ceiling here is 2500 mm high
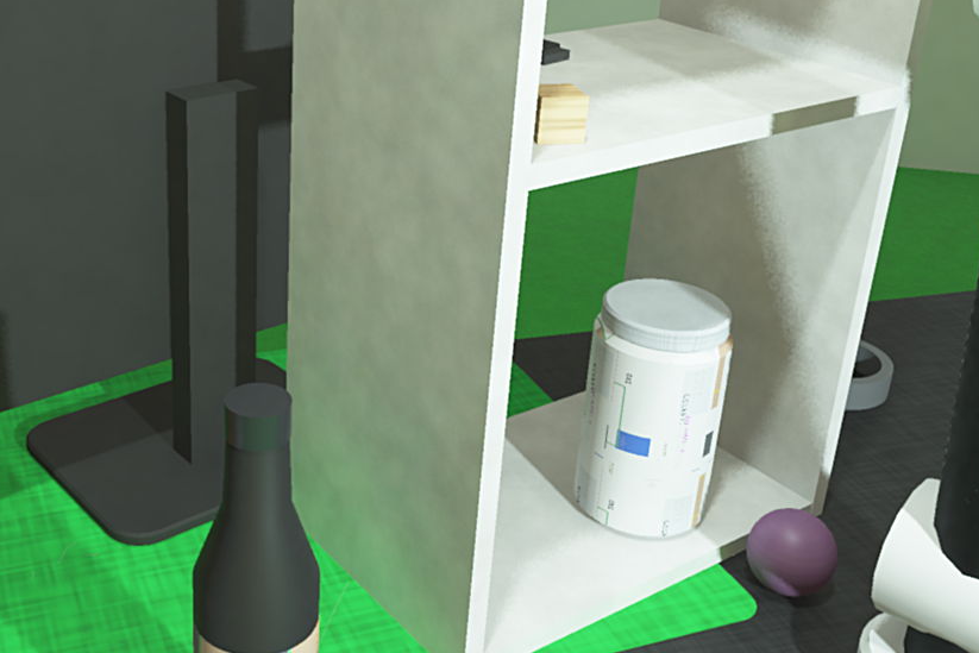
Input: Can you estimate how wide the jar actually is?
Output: Roughly 84 mm
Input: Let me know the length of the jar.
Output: Roughly 168 mm
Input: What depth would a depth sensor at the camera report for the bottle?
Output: Roughly 559 mm
